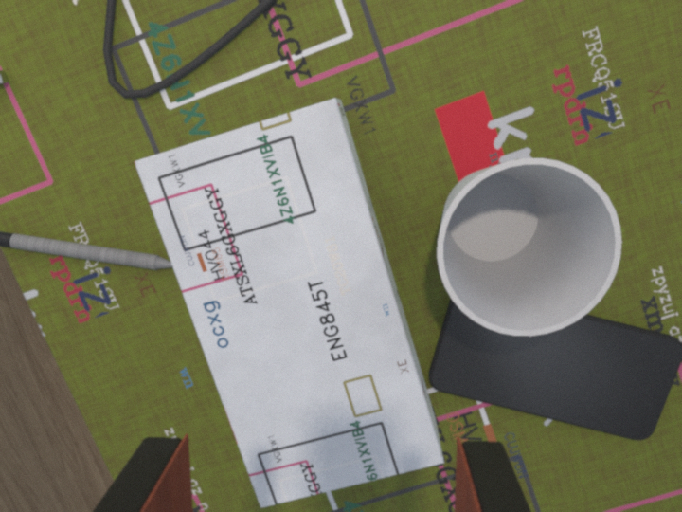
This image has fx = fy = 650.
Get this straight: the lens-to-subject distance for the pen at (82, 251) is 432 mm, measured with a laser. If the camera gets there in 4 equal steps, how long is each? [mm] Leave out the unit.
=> 108
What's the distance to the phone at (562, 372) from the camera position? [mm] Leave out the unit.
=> 435
